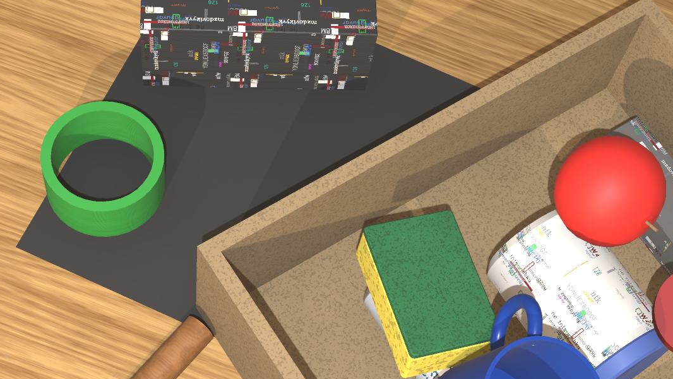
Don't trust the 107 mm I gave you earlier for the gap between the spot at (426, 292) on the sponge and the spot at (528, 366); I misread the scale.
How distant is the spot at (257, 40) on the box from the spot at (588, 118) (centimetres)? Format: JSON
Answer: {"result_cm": 28.5}
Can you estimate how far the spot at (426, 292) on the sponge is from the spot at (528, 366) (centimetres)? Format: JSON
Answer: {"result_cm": 8.7}
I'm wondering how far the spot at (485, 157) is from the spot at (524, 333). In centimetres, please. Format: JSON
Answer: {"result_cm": 15.1}
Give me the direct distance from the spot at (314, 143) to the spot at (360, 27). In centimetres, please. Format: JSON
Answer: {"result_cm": 10.9}
